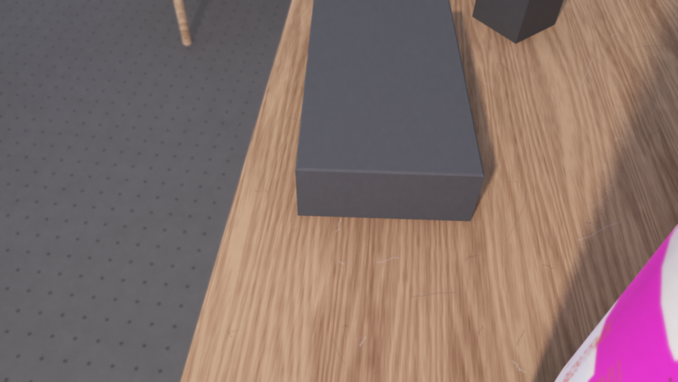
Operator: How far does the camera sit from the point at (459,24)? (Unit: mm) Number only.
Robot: 347
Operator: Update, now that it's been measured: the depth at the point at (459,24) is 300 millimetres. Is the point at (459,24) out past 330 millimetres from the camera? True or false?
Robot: false
